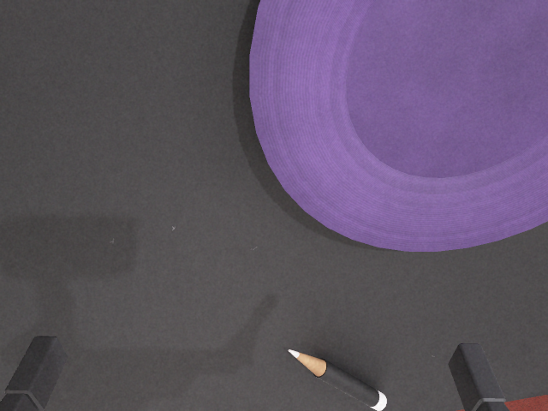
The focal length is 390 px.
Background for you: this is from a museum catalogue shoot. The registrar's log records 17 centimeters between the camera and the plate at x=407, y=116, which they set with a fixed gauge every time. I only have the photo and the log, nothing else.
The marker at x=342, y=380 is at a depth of 28.8 centimeters.
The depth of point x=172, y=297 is 24.4 centimeters.
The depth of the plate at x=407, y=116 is 17 centimeters.
